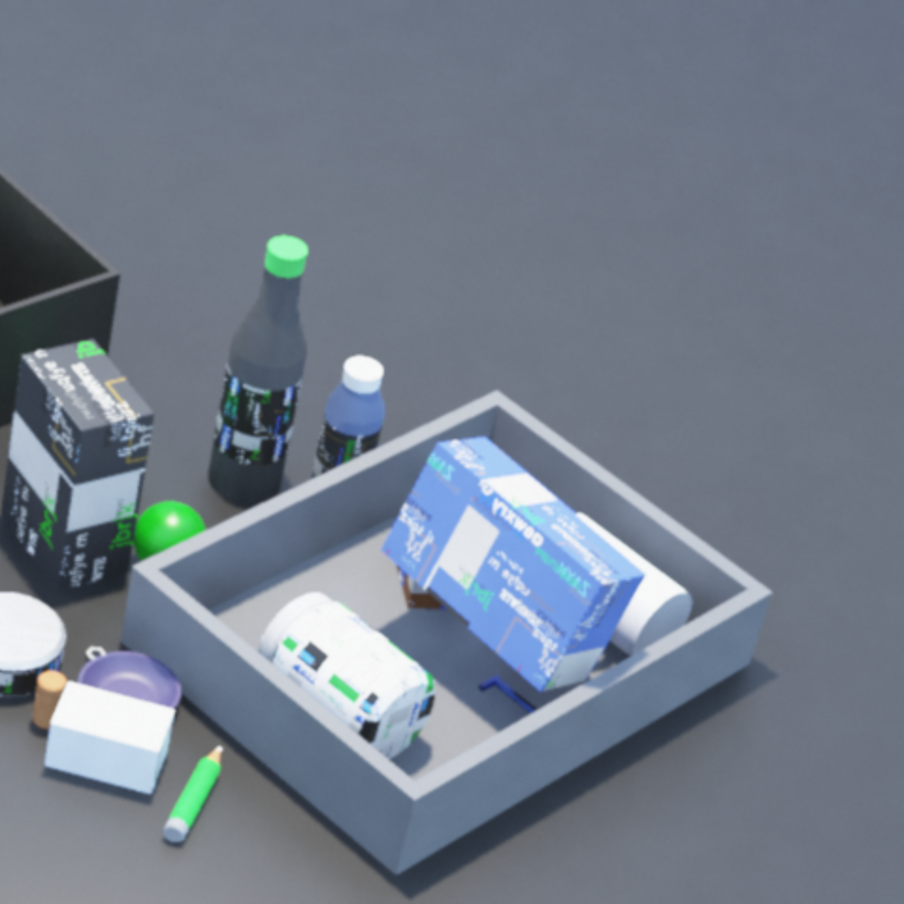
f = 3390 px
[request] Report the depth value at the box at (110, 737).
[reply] Around 2.42 m.
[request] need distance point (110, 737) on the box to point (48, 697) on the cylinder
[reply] Around 0.07 m.
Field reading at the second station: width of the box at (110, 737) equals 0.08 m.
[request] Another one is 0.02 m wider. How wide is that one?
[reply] 0.1 m.
